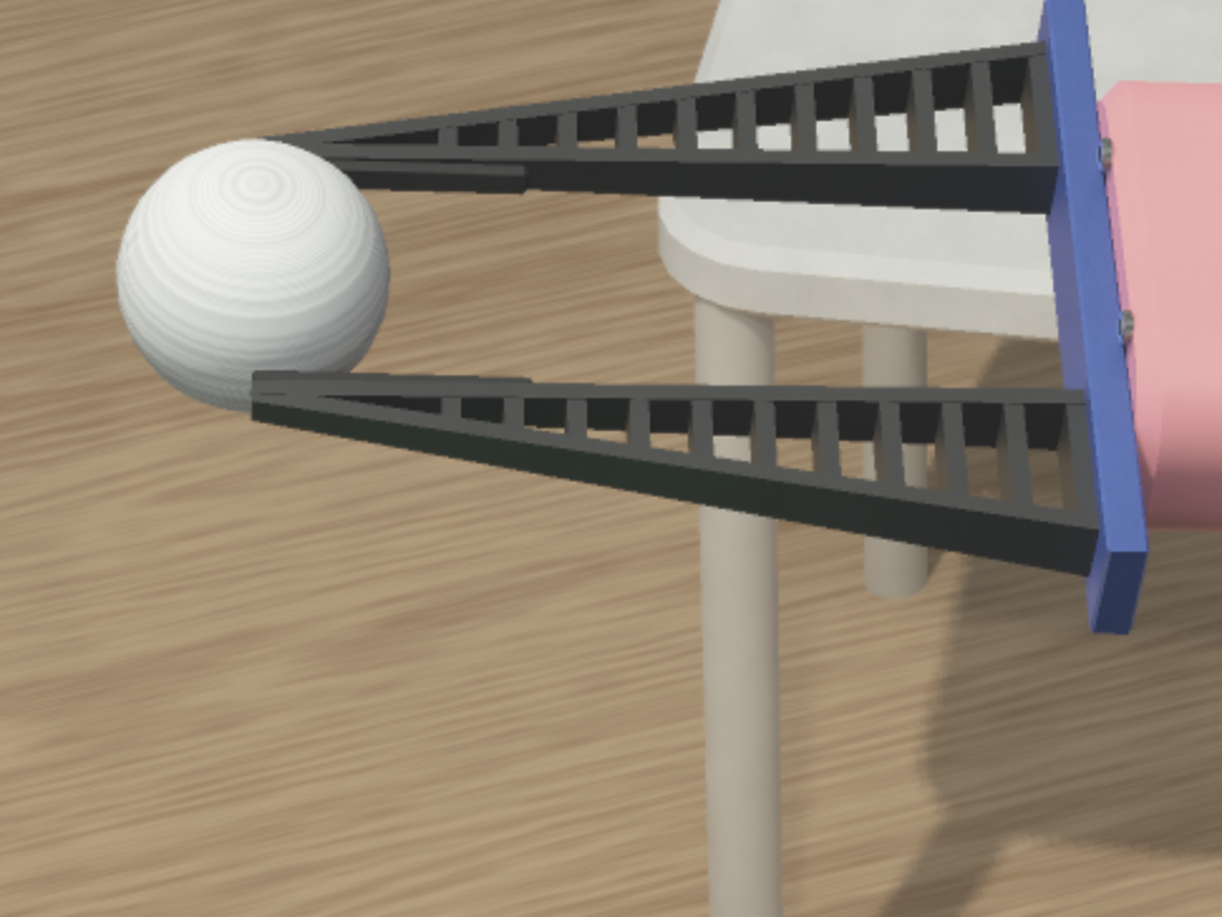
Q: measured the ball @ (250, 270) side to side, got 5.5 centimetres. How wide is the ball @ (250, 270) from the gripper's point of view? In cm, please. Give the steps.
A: True size = 5.5 cm, as given
Answer: 5.5 cm
